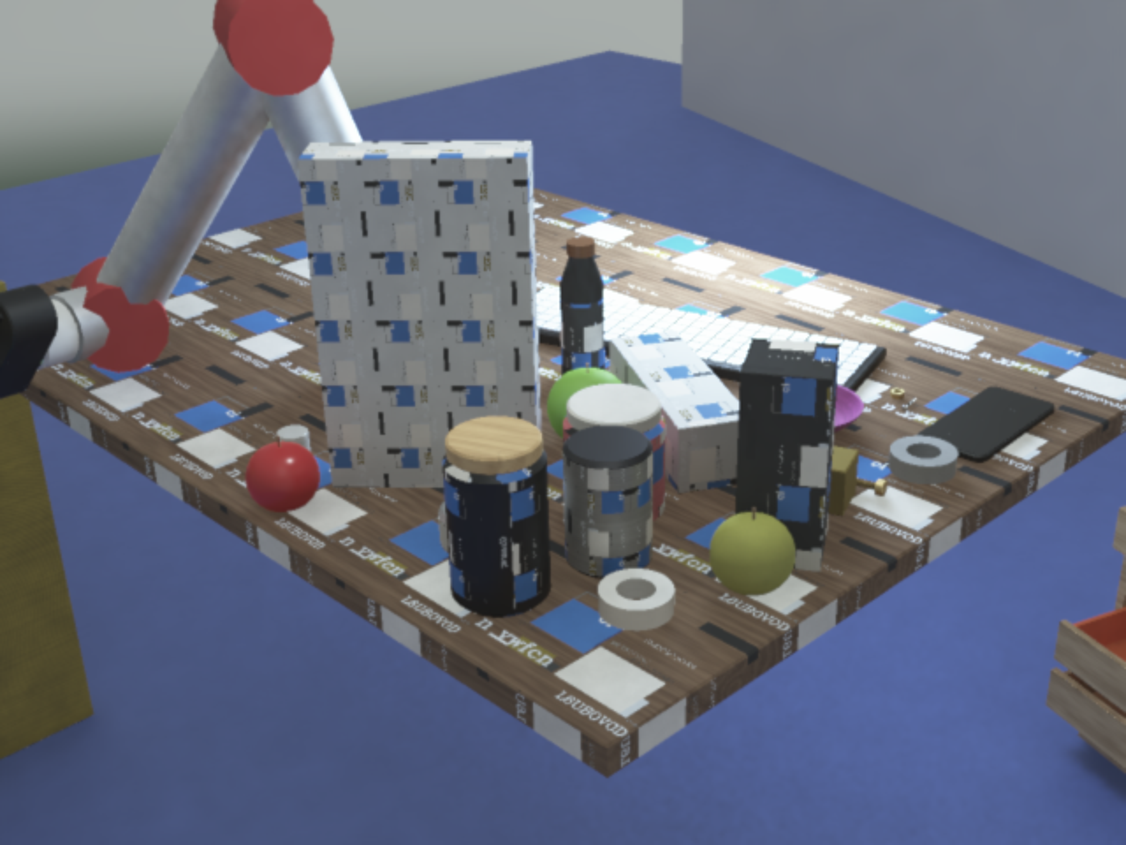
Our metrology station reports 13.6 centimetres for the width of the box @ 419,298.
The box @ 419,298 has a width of 13.6 centimetres.
